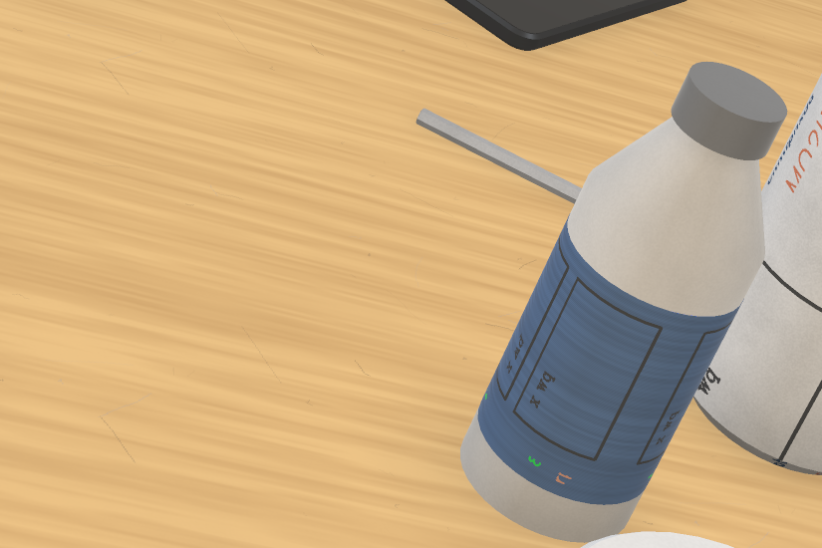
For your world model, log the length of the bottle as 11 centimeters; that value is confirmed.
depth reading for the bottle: 52.5 centimeters
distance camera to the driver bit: 68.3 centimeters
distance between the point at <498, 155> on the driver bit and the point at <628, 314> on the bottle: 16.6 centimeters
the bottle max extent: 11 centimeters
